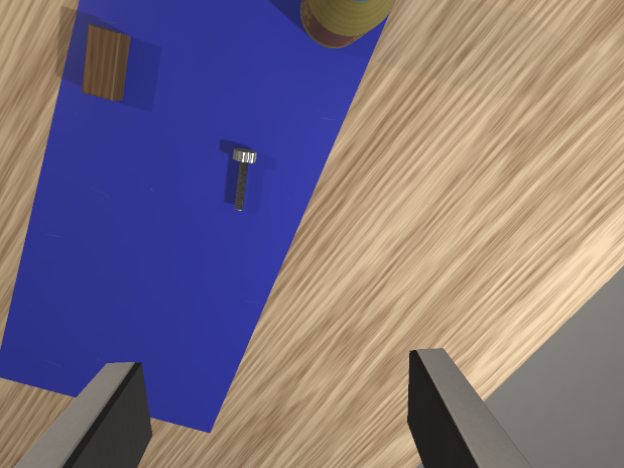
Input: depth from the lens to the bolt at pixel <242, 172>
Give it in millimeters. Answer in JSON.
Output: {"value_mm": 349}
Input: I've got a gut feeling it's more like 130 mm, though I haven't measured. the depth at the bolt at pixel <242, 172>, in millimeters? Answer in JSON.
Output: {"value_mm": 349}
